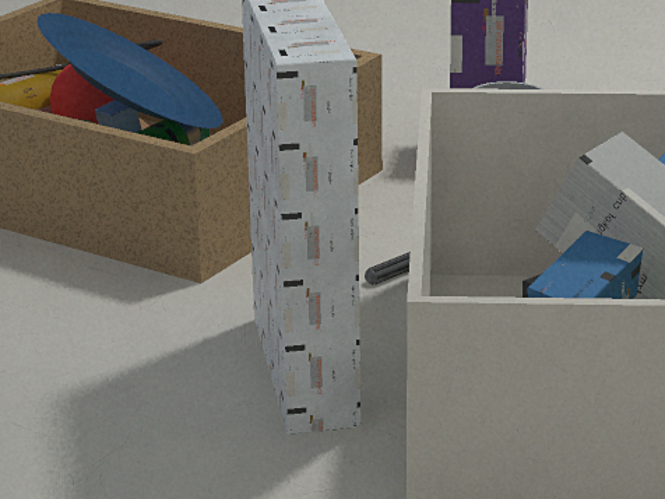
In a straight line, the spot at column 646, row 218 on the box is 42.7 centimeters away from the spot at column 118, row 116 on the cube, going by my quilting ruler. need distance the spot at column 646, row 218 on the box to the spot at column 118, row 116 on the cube 42.7 centimeters
